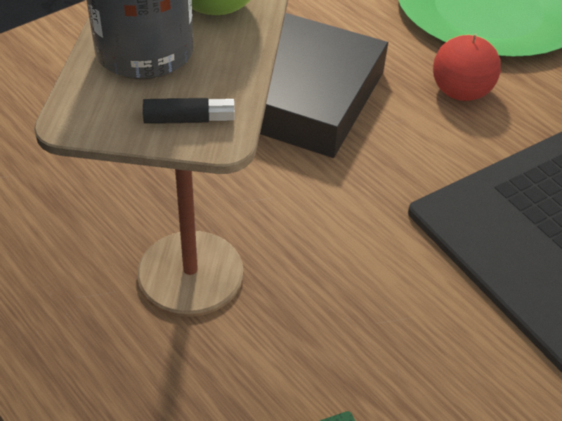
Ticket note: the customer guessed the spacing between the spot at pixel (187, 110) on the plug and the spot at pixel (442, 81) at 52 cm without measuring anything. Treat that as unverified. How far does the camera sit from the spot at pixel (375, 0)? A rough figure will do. 100 cm
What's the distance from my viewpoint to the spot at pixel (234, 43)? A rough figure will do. 53 cm
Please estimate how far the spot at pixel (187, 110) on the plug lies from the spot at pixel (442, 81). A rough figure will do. 45 cm
